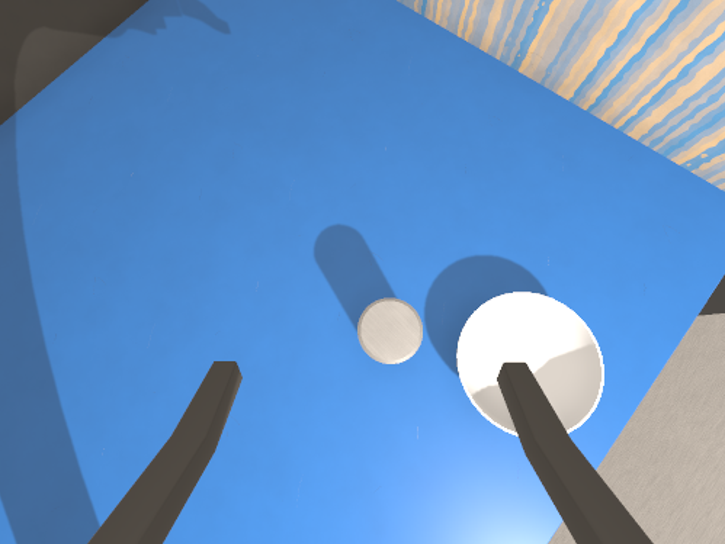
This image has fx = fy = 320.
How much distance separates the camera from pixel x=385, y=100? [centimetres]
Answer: 55
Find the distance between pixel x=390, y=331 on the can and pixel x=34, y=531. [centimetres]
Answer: 56
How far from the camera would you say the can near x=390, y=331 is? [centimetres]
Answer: 35
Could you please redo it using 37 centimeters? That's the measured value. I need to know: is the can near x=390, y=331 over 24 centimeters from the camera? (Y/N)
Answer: Y
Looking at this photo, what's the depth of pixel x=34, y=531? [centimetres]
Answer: 45
